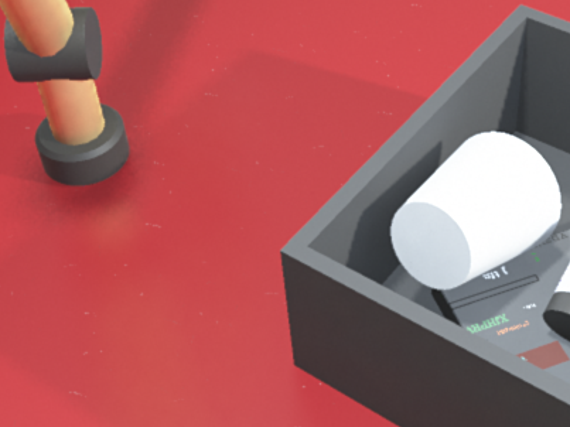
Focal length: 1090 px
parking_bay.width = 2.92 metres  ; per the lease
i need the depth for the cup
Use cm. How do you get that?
True span: about 7.7 cm
Endpoints: (434, 173), (516, 255)
Span in pixels = sqrt((516 - 434)^2 + (255 - 173)^2) = 116 px
Depth = focal length * true span / span in pixels = 1090 * 7.7 / 116 = 72.4 cm
